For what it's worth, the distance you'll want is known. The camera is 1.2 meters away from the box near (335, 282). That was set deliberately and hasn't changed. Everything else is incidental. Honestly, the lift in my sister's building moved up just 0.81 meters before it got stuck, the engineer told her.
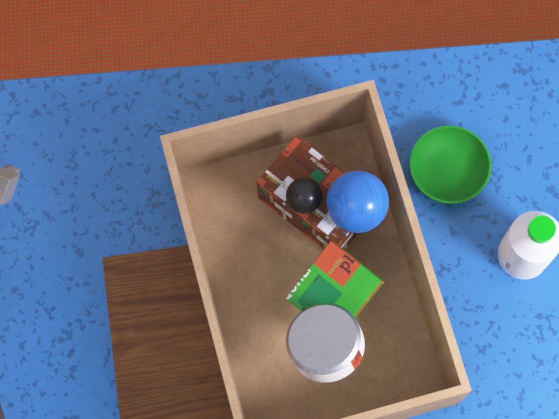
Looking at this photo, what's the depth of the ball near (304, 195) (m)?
Depth: 1.21 meters.
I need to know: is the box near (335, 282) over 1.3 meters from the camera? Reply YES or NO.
NO
